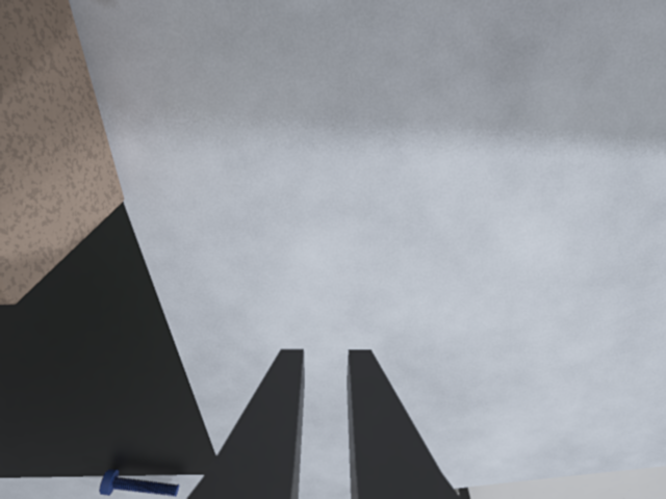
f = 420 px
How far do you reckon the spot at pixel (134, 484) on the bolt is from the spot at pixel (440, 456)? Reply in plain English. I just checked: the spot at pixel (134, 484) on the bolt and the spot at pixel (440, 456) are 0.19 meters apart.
According to the information above, 0.19 meters.
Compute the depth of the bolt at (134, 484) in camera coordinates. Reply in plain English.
That's 0.259 meters.
